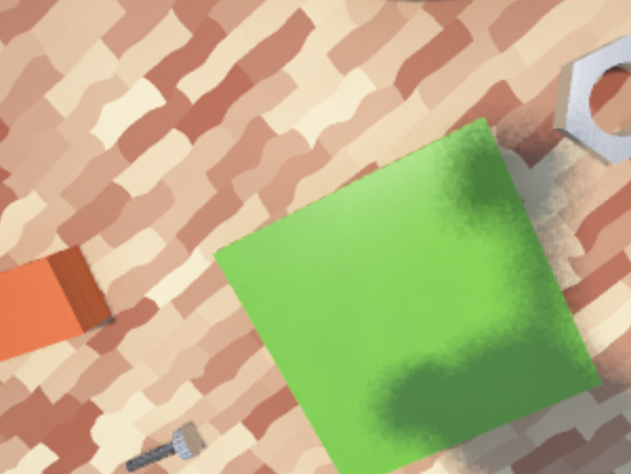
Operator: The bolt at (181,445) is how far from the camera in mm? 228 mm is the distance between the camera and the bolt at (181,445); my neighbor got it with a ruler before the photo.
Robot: That's given as 228 mm.
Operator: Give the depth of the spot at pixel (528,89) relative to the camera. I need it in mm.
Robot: 197 mm from the camera.
